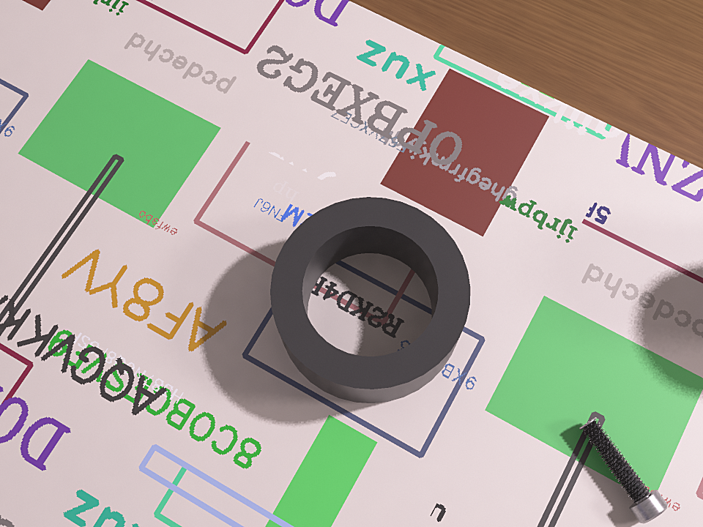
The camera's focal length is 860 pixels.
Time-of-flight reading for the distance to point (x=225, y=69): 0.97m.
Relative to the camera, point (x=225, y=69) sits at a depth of 0.97m.
